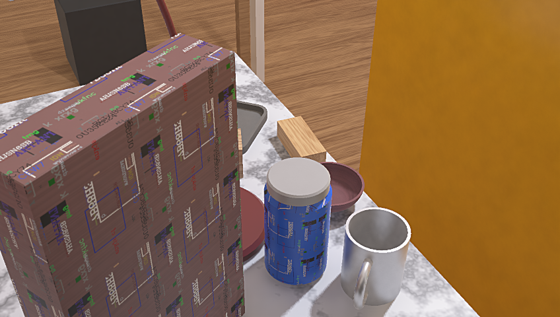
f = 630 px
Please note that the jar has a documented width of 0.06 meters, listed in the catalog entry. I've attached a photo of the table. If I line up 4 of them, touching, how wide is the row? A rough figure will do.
0.24 meters
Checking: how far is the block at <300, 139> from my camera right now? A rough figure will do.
~0.77 meters
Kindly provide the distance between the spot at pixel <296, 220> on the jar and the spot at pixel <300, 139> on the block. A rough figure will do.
~0.23 meters
